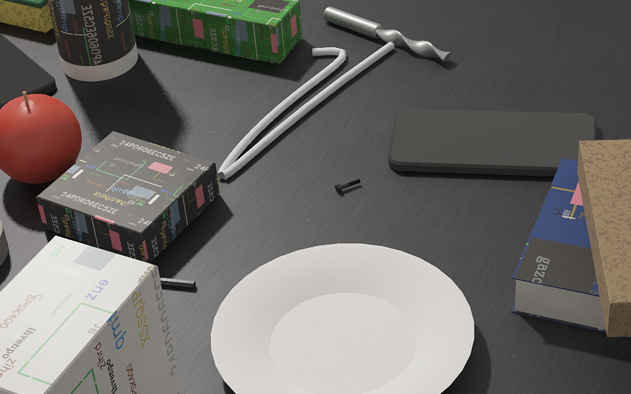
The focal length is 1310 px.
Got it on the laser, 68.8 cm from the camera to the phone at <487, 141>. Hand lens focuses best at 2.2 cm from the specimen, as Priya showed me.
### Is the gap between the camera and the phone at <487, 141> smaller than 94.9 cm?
yes

